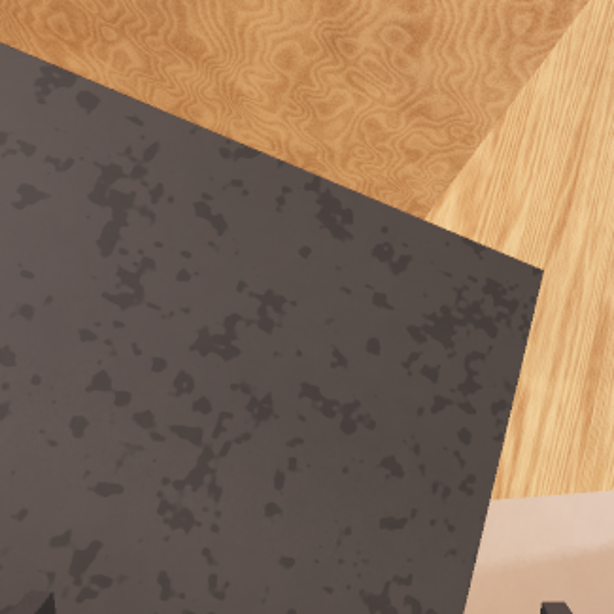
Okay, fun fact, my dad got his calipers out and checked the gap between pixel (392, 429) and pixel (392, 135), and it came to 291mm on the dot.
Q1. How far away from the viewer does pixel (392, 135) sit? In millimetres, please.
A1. about 422mm

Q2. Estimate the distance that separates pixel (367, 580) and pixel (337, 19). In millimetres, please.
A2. about 302mm

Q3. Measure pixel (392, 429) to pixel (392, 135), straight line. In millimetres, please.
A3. 291mm

